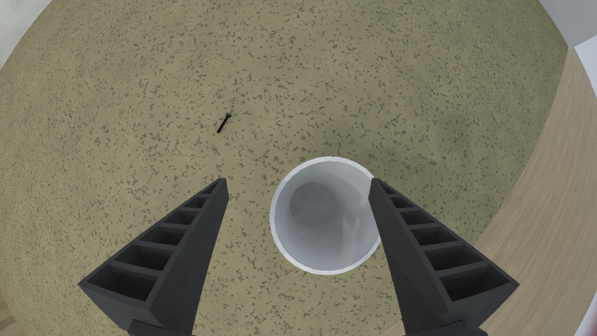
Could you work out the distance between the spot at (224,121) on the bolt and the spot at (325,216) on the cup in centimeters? 15.5
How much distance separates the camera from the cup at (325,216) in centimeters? 25.5
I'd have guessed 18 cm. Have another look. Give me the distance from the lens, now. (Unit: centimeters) 25.5
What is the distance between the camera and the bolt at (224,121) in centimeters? 25.7
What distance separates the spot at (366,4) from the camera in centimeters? 28.8
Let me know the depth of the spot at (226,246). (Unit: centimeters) 24.9
